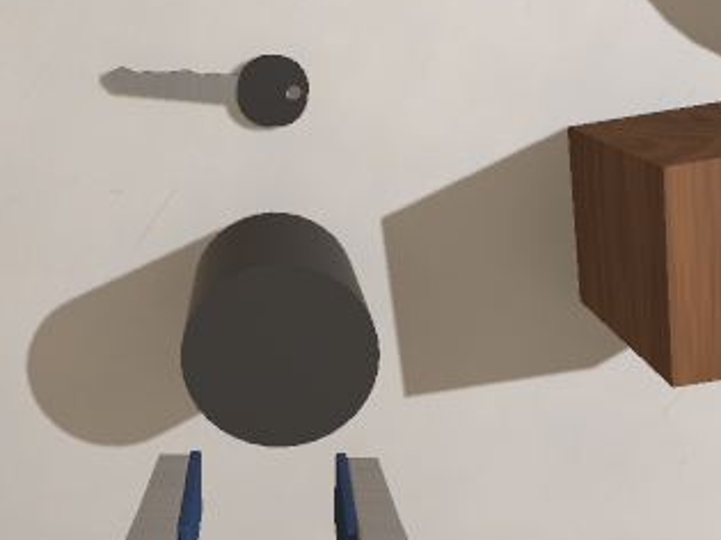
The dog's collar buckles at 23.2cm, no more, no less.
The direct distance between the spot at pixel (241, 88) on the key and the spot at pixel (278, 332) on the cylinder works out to 6.4cm.
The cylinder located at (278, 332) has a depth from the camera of 18cm.
